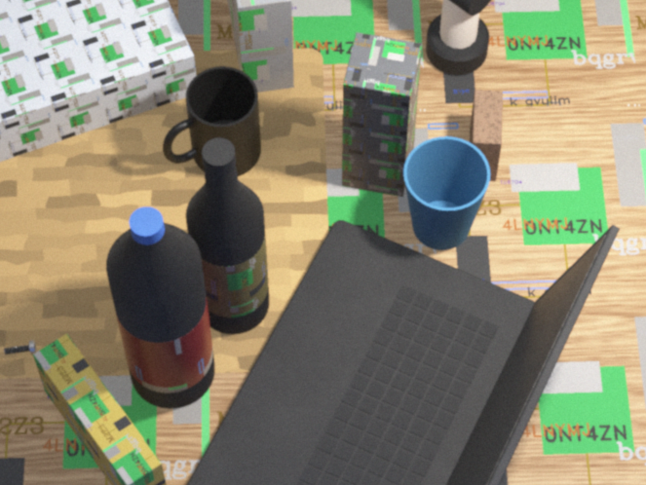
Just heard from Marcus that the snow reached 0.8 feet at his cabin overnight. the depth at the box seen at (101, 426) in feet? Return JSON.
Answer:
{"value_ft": 5.7}
